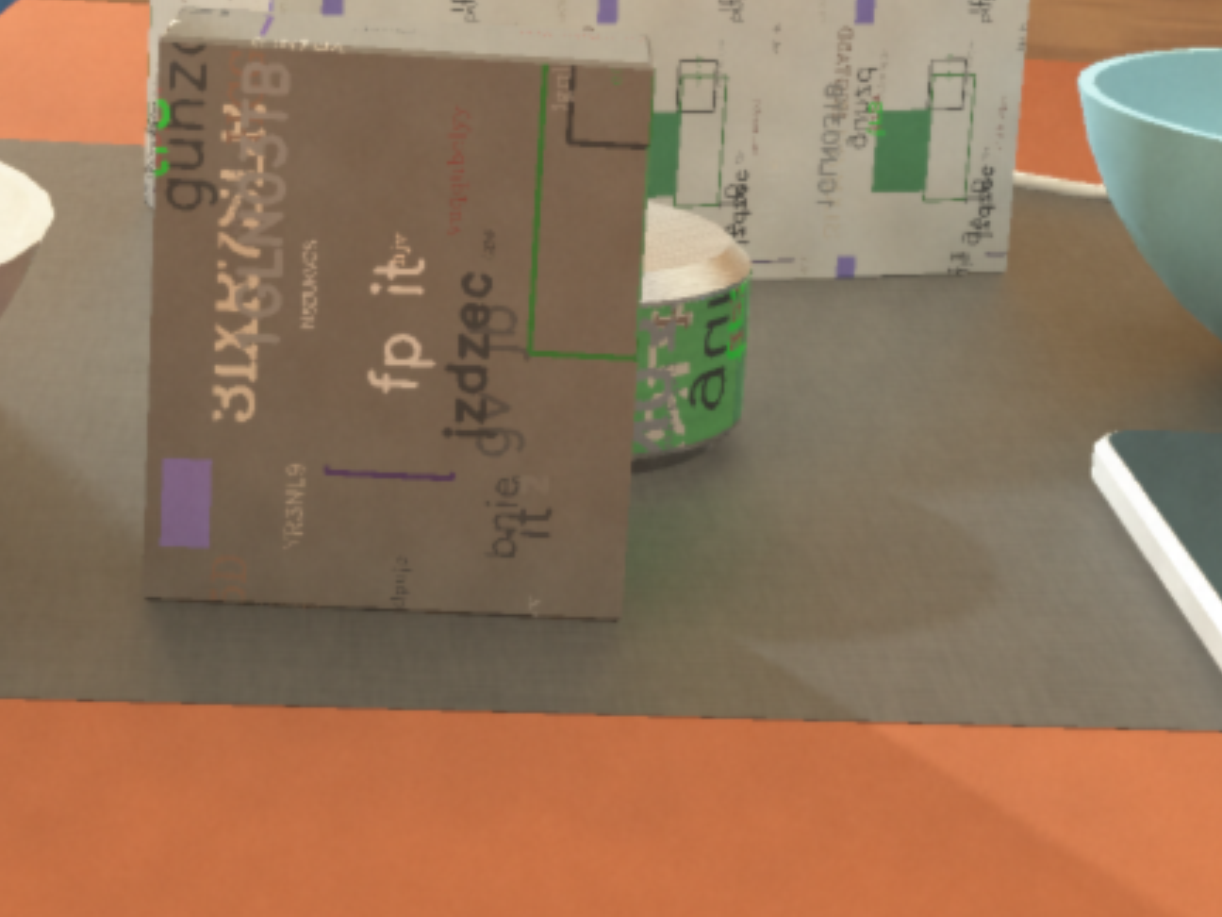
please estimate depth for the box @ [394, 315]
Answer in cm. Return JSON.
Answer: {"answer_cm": 50.1}
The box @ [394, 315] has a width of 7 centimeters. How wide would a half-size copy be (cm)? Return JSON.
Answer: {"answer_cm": 3.5}
